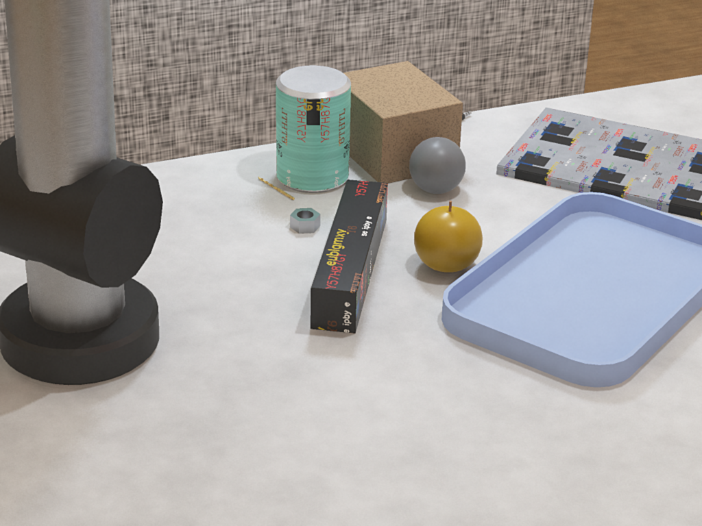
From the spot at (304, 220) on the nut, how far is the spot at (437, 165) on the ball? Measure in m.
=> Close to 0.148 m.
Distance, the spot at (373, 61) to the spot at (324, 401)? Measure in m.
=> I get 0.875 m.
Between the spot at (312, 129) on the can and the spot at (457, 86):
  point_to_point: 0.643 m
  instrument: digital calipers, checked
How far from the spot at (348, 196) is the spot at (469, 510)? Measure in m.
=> It comes to 0.425 m.
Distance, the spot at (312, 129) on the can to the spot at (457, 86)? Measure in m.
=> 0.643 m, going by the figure you gave.
